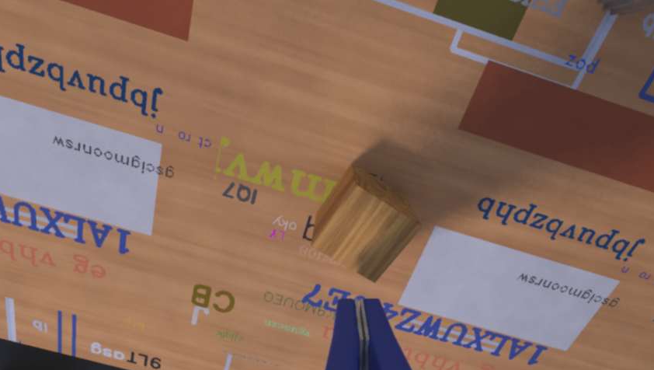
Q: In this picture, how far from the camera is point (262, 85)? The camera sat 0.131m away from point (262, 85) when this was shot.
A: 0.131m
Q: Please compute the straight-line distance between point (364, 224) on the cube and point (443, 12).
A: 0.091m
